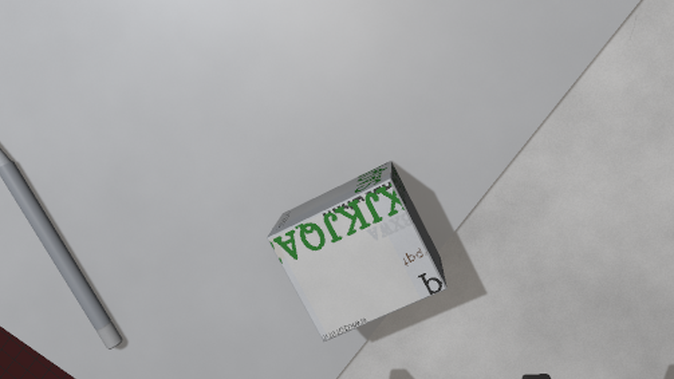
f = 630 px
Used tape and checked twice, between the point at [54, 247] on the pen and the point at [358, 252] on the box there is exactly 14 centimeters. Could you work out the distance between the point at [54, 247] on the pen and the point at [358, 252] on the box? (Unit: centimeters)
14 centimeters
